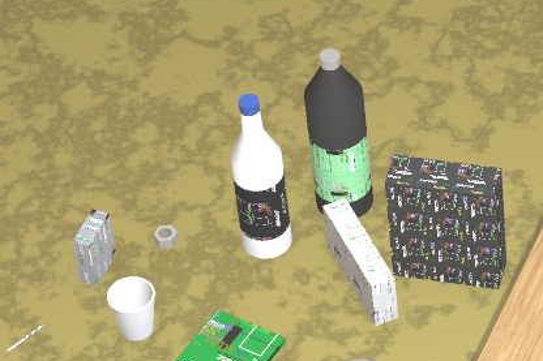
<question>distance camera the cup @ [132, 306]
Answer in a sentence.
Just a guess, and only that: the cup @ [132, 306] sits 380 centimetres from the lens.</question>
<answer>The camera is 491 centimetres from the cup @ [132, 306].</answer>
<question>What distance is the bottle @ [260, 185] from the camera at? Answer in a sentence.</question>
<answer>It's roughly 488 centimetres from the lens.</answer>
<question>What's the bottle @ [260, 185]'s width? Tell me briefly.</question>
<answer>7 centimetres, roughly.</answer>
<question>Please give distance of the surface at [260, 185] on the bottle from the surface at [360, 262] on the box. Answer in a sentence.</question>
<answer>It comes to 19 centimetres.</answer>
